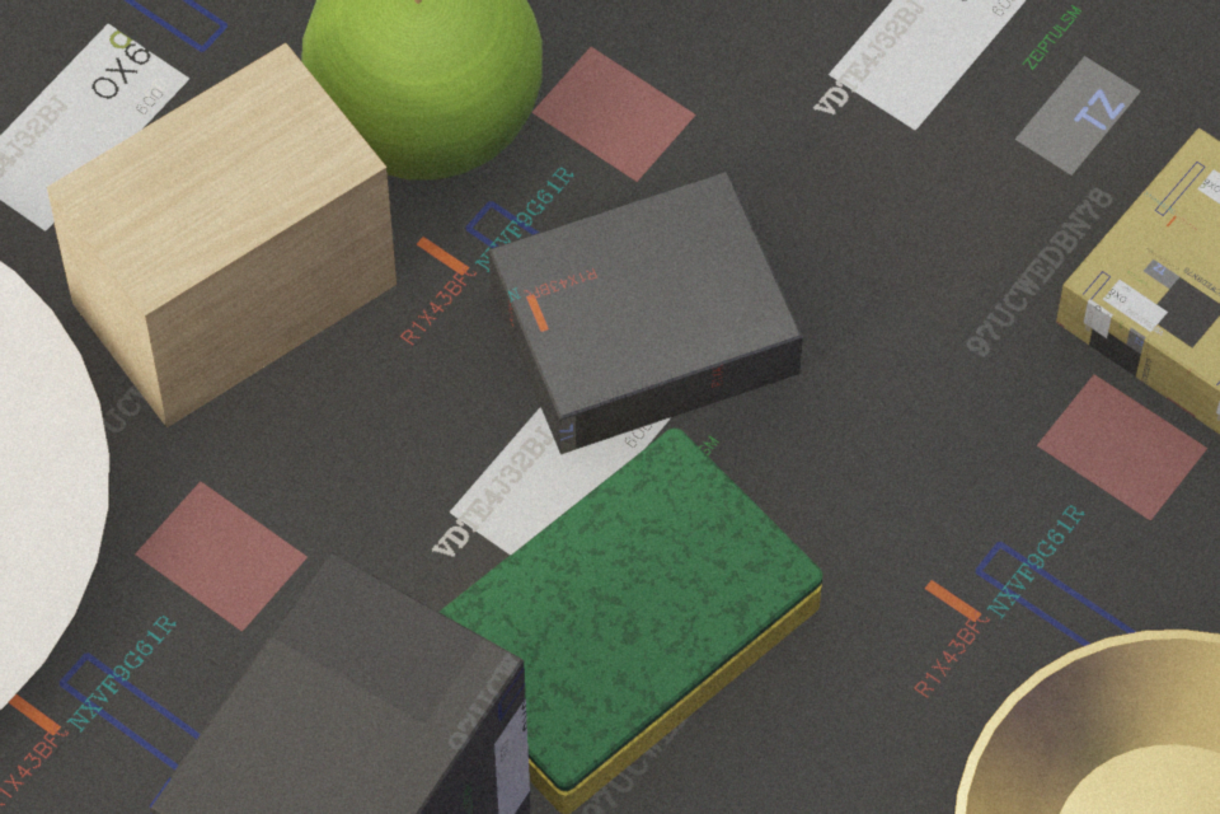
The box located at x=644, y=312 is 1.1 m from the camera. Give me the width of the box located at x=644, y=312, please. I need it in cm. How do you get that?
Depth ≈ 110.0 cm (given)
Endpoints: (518, 354), (770, 269)
Apparent span = √((770 - 518)² + (354 - 269)²) = 266 px
Focal length ≈ 4390 px
True span = depth × apparent span / focal length = 110.0 × 266 / 4390 = 6.7 cm
